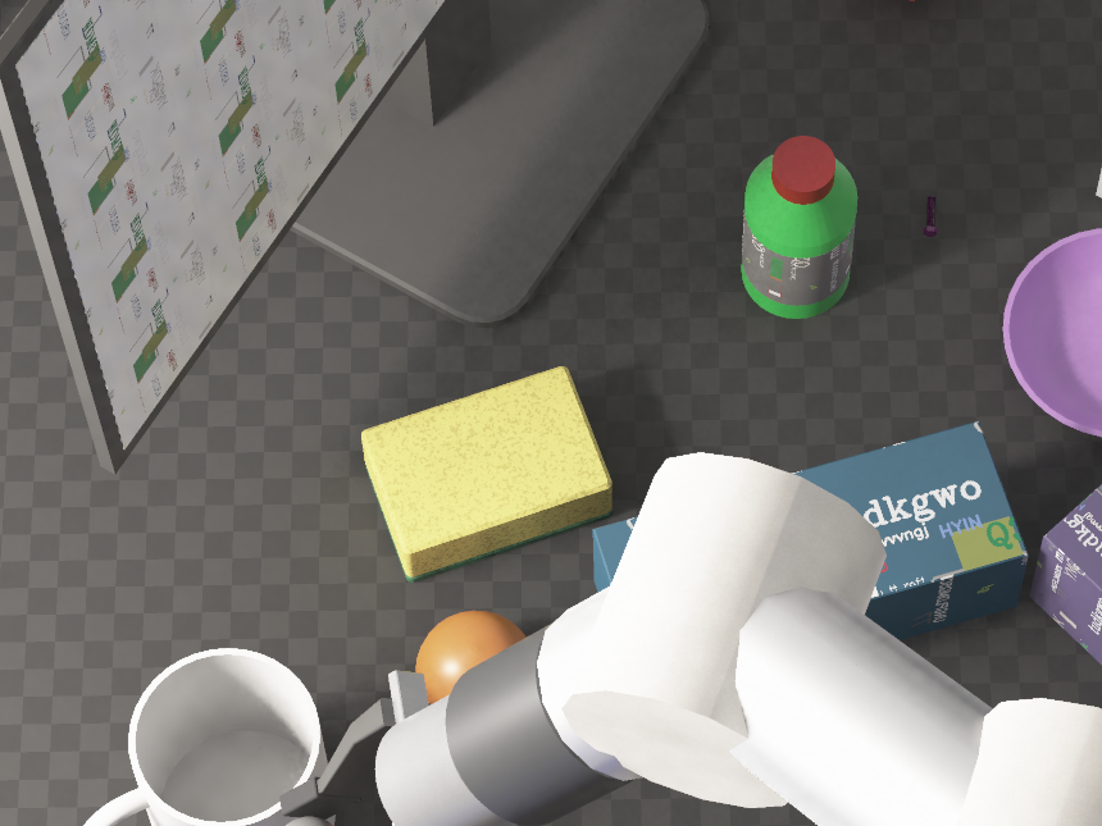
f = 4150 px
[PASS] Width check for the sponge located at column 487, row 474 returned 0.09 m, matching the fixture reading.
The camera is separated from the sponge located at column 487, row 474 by 2.34 m.
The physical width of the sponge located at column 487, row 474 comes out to 0.09 m.
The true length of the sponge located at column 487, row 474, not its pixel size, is 0.13 m.
